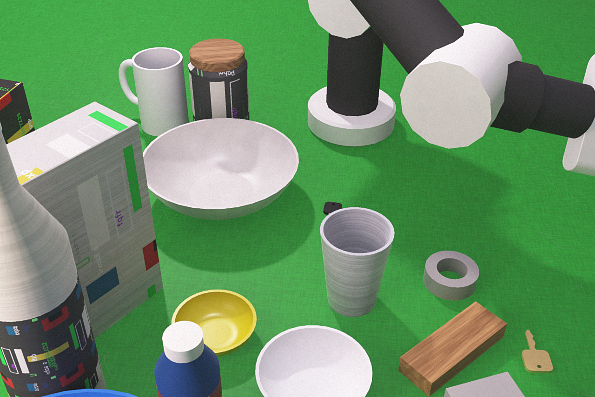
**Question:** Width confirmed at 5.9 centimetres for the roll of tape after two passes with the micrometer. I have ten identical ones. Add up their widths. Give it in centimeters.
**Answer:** That comes to 59 centimetres.

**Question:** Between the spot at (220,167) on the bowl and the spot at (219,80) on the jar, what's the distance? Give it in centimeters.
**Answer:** It comes to 12.1 centimetres.

